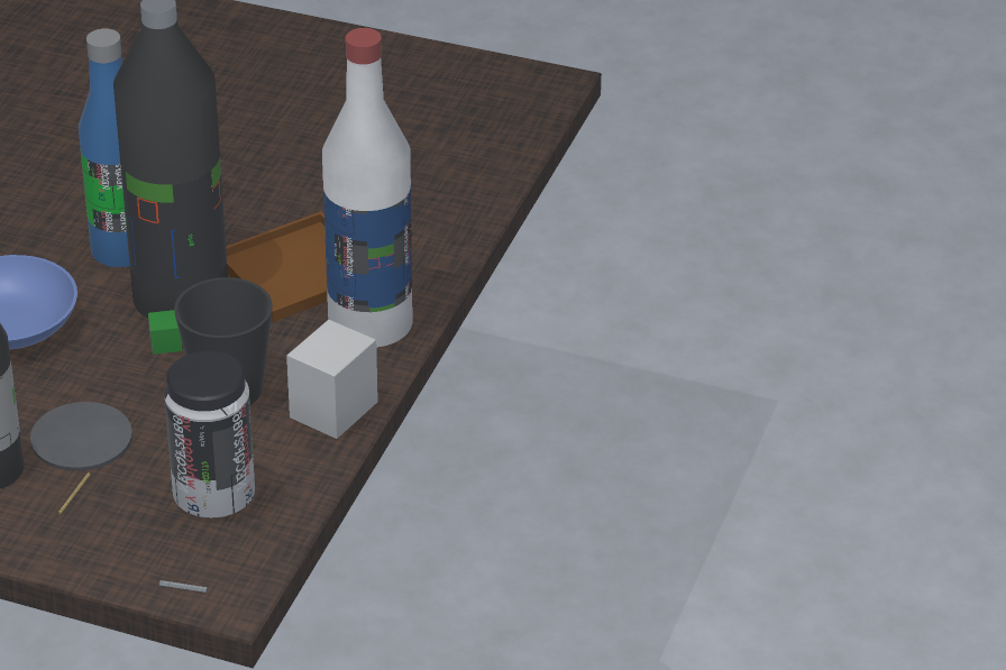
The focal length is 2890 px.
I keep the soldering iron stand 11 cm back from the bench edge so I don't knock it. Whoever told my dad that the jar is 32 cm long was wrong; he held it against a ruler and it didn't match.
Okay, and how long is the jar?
14 cm
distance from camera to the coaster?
249 cm
